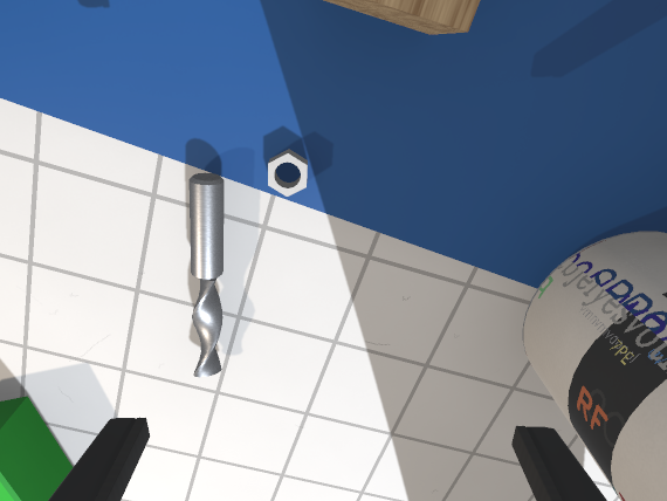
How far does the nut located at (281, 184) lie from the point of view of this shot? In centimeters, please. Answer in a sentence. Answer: The camera sees the nut located at (281, 184) at a depth of 15.3 cm.
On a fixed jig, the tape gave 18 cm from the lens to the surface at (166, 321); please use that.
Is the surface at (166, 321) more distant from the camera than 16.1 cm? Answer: Yes.
